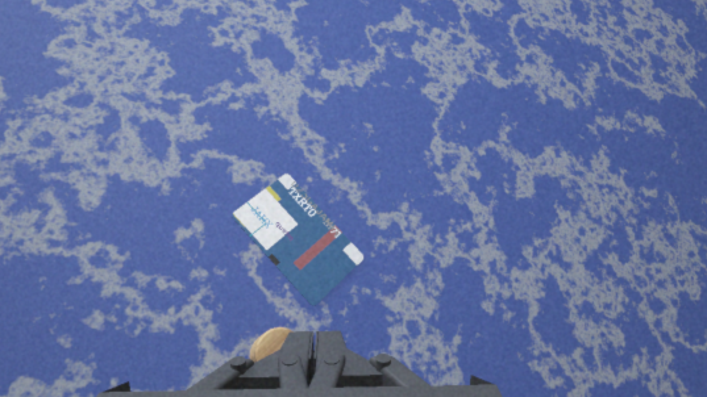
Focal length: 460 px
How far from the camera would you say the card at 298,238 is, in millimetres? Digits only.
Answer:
327
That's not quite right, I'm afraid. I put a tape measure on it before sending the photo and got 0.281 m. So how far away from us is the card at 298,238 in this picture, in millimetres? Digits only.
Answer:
281
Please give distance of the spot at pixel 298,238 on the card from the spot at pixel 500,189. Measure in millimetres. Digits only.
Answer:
162
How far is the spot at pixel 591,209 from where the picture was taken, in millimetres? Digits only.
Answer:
369
